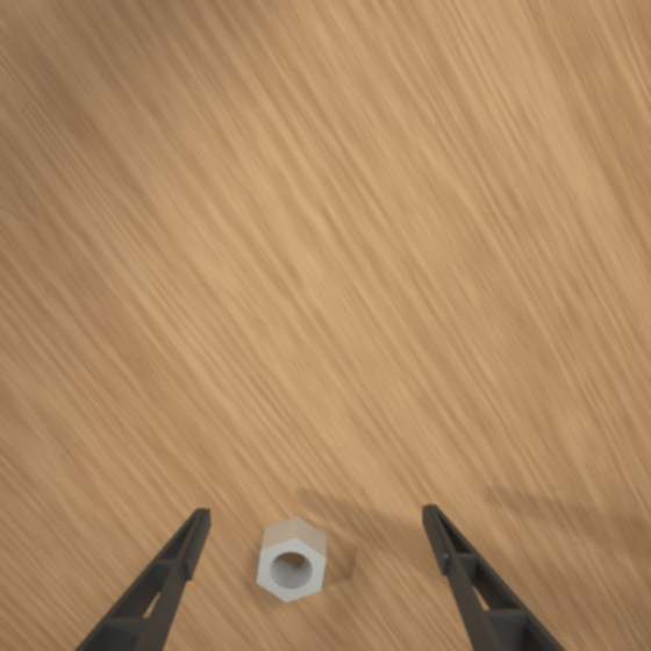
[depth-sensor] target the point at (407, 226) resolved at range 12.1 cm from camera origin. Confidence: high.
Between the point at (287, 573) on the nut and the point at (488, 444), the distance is 7.6 cm.
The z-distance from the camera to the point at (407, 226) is 12.1 cm.
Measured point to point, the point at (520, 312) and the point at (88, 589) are 16.6 cm apart.
